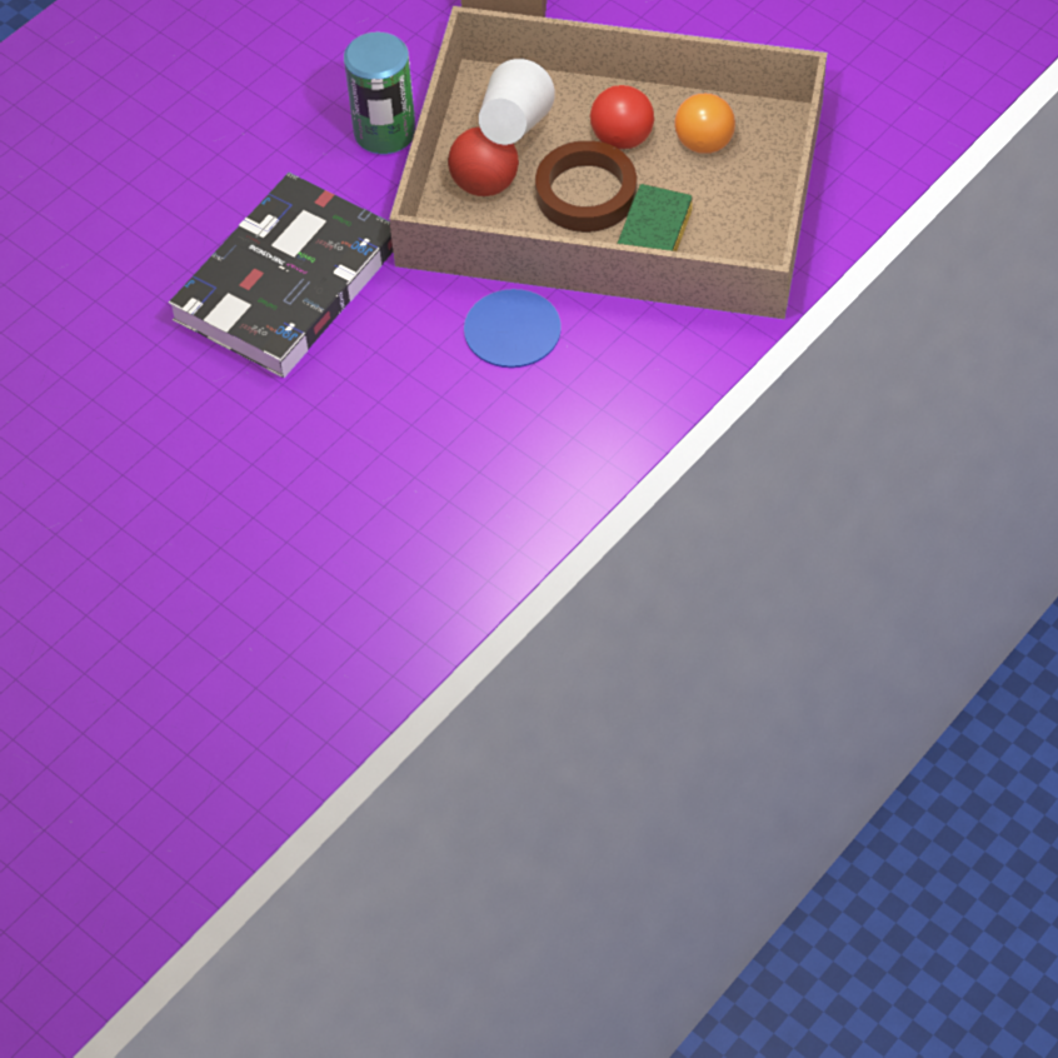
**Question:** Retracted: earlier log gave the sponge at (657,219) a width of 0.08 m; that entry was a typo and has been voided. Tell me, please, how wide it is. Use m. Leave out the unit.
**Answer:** 0.06

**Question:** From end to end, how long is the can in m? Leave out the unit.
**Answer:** 0.13

